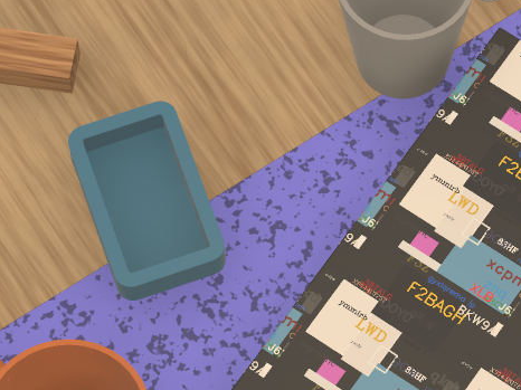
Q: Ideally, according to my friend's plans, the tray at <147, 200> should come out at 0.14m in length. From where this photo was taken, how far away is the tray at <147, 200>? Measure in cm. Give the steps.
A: Physical size ≈ 9.8 cm
Opposite edges: (117, 114), (177, 285)
Apparent size = √((177 − 117)² + (285 − 114)²) = 181 px
Focal length ≈ 3270 px
Depth = focal length × physical size ÷ apparent size = 3270 × 9.8 ÷ 181 = 177.0 cm
